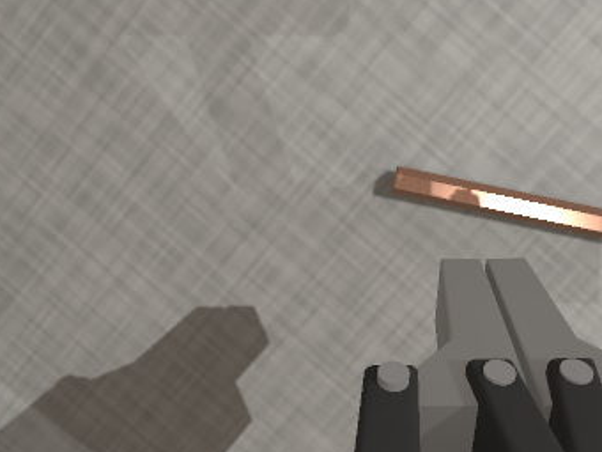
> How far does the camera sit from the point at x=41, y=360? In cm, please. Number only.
22
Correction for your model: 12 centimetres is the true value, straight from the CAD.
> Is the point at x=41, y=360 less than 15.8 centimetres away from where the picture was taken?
yep
